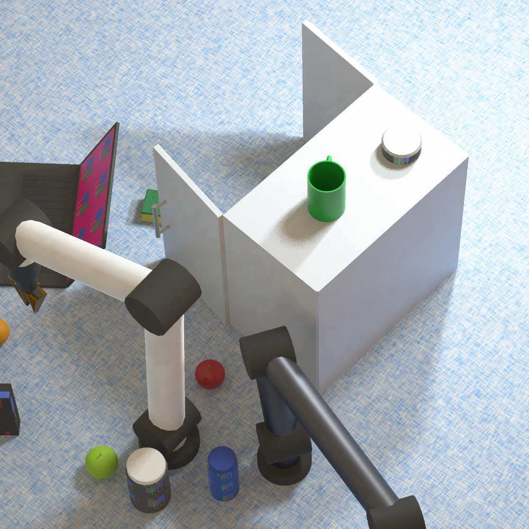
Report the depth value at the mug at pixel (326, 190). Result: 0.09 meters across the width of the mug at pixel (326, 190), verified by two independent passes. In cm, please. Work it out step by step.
True span ≈ 9.0 cm (as stated)
Opposite edges: (307, 188), (345, 188)
Apparent span = 345 − 307 = 38 px
Focal length ≈ 2190 px
Distance = focal length × true span ÷ apparent span = 2190 × 9.0 ÷ 38 = 518.7 cm
